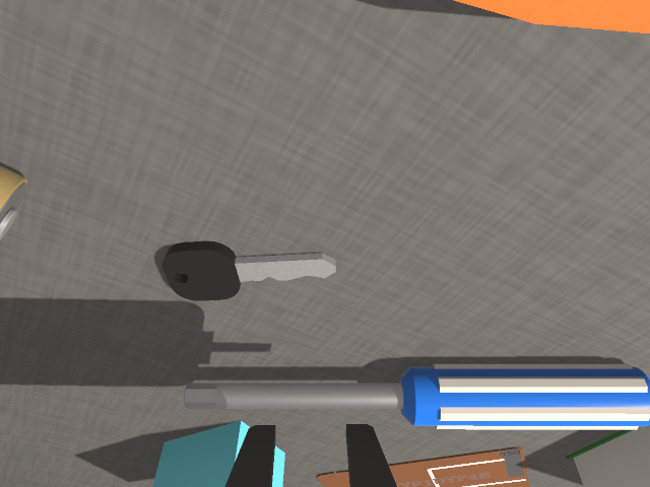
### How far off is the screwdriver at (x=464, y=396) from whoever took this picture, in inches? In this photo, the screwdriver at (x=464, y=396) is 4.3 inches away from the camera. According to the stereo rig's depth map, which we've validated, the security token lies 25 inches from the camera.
I'll go with the given 4.3 inches.

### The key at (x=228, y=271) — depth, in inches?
3.7 inches from the camera.

